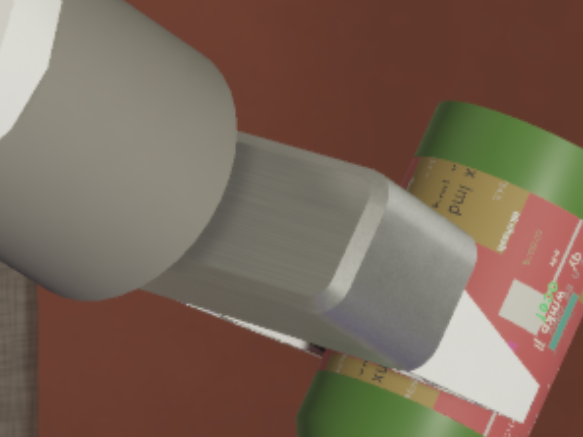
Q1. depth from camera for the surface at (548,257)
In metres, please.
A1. 1.35m or so.

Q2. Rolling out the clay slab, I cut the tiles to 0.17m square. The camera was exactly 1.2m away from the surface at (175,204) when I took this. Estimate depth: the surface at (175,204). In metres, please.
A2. 1.2m.

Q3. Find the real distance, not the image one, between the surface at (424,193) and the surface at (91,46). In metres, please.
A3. 0.15m

